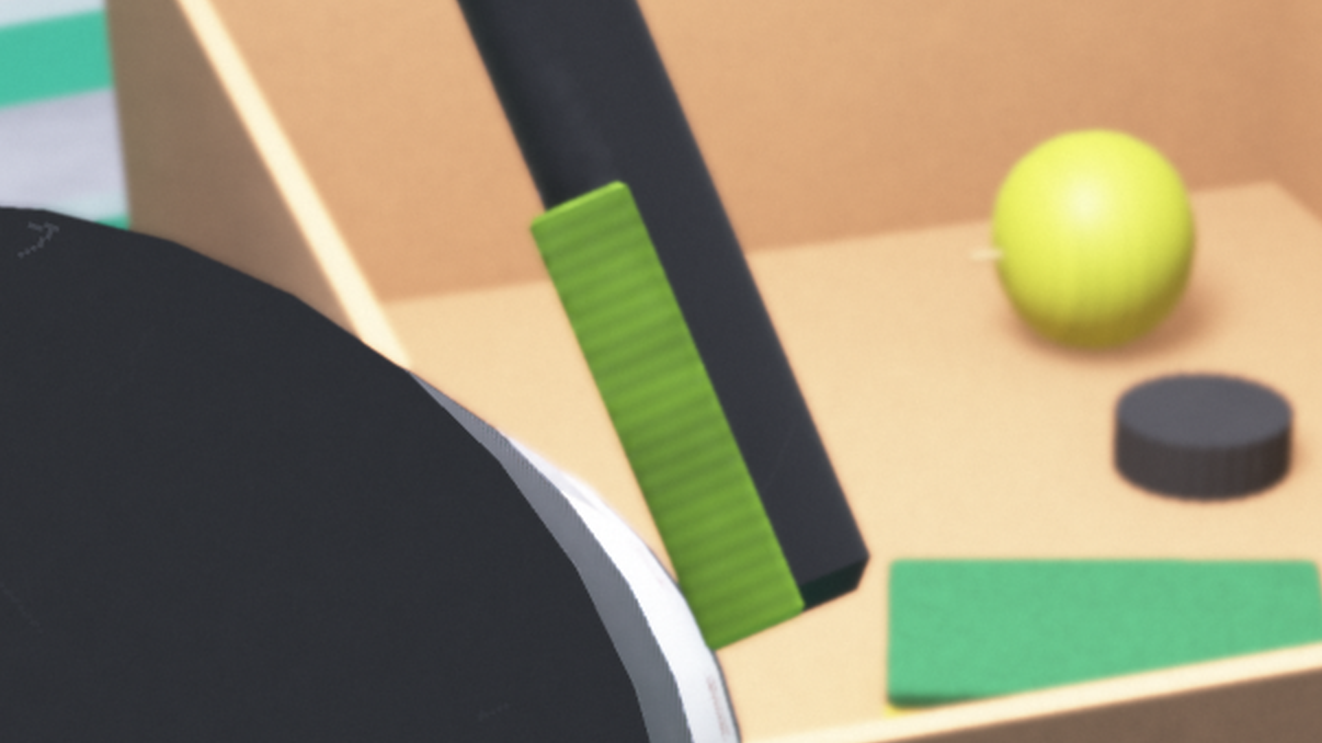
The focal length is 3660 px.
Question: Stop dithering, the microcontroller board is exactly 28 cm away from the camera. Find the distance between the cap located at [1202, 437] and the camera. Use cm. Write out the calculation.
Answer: True size ≈ 5.1 cm
Endpoints: (1112, 437), (1292, 437)
Size in the image = 1292 − 1112 = 180 px
Depth = focal length × true size ÷ size in the image = 3660 × 5.1 ÷ 180 = 103.7 cm
